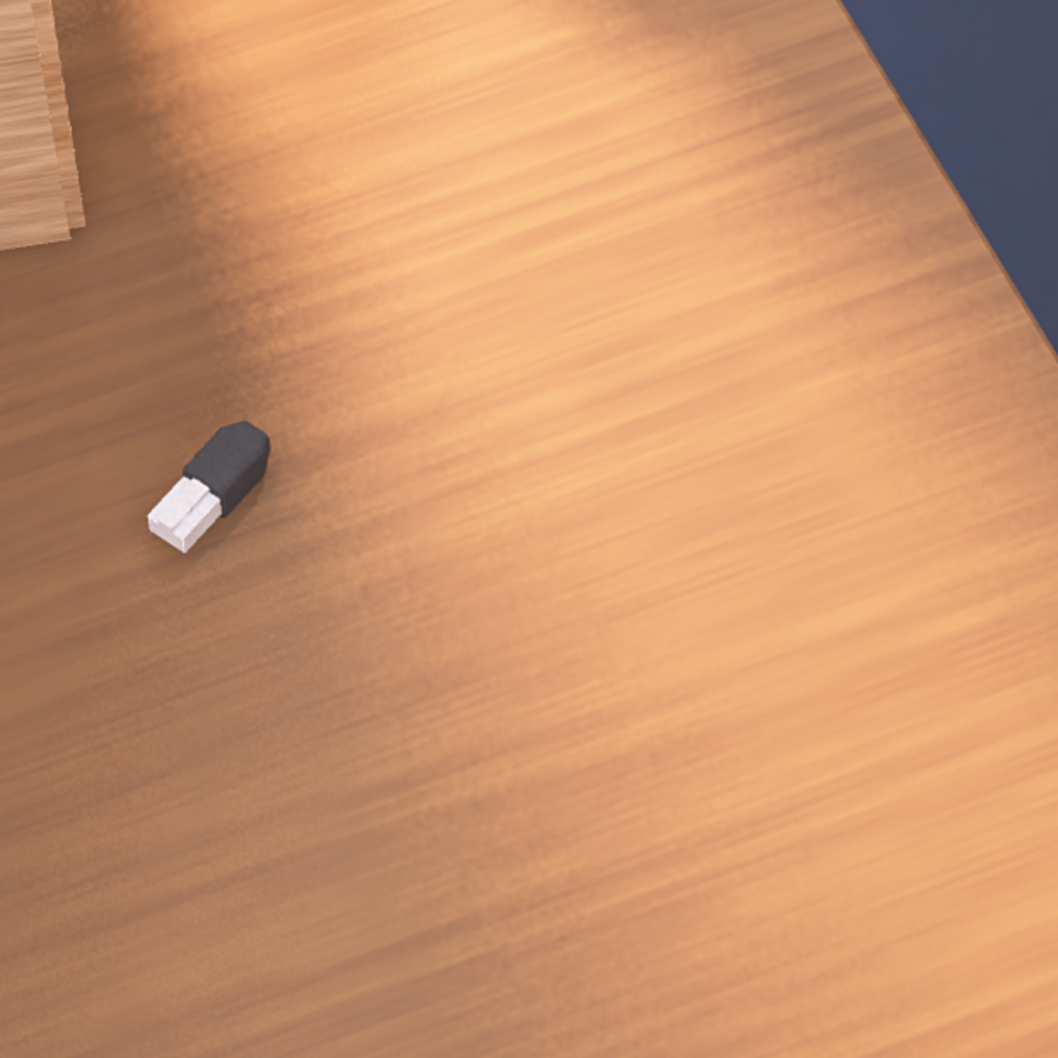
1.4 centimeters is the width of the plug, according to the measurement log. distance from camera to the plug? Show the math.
Real size = 1.4 cm (your figure)
Edges: (188, 464), (235, 507)
Size in pixels = √((235 - 188)² + (507 - 464)²) = 64 px
Focal length ≈ 3710 px
Distance from the camera = focal length · real size / size in pixels = 3710 · 1.4 / 64 = 81.2 cm
